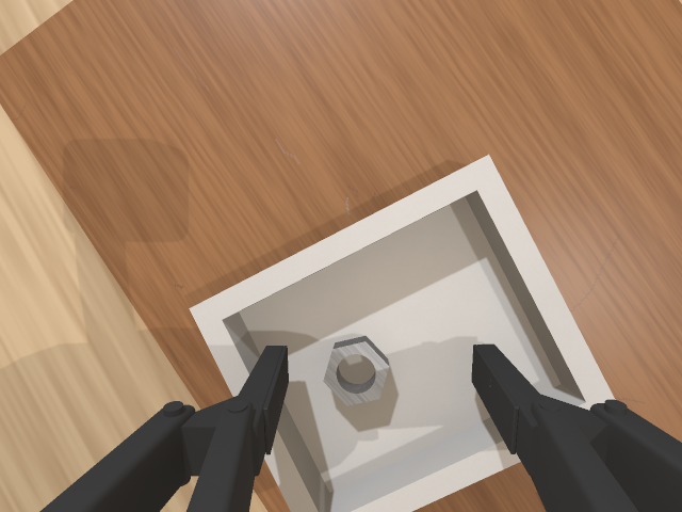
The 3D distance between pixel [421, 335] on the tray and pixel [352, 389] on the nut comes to 3 cm.
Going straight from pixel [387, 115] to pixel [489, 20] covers 4.7 cm.
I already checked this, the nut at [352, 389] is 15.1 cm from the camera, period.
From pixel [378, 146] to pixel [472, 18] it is 5.4 cm.
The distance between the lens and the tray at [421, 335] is 15.6 cm.
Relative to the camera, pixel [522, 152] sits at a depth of 15.5 cm.
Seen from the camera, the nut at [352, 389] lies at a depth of 15.1 cm.
